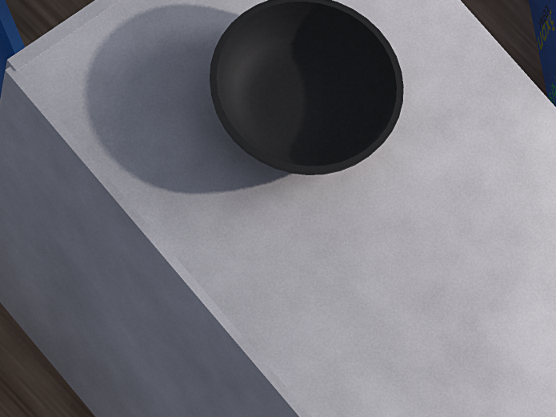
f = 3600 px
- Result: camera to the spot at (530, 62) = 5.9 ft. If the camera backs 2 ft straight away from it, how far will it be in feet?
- 7.9 ft.
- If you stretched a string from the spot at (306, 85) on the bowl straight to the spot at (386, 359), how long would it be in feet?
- 0.4 ft.
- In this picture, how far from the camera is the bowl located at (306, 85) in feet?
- 5 ft.
